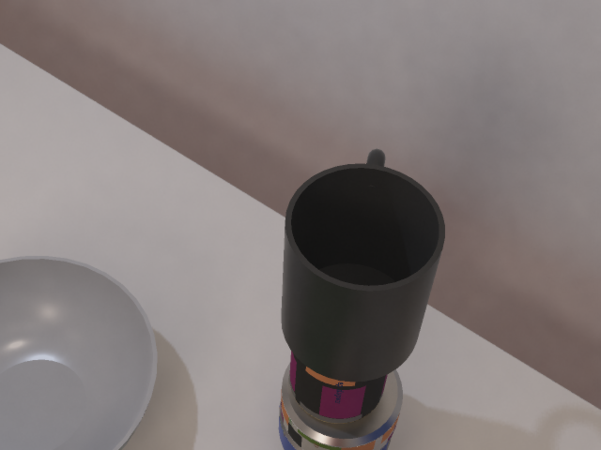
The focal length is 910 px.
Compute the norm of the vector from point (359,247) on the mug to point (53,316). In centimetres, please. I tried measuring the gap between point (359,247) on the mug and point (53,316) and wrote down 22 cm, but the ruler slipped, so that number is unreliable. 30 cm
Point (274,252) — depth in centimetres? 78.7 cm
